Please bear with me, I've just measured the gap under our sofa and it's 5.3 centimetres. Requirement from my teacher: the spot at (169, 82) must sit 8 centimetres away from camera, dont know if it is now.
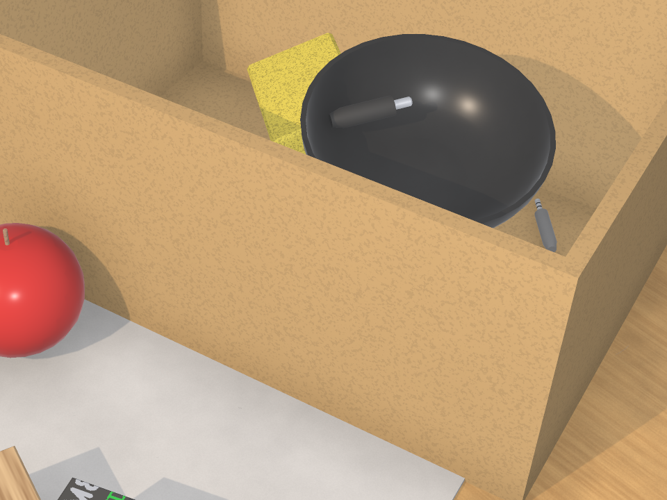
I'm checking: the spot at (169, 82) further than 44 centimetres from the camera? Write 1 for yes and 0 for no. 1
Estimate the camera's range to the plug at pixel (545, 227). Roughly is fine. About 82 centimetres.
